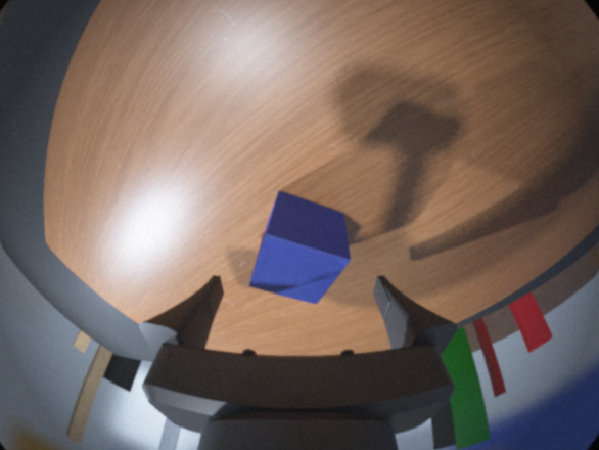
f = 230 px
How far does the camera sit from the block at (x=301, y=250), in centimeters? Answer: 8.7
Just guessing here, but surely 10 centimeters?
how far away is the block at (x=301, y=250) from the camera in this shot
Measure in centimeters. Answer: 8.7
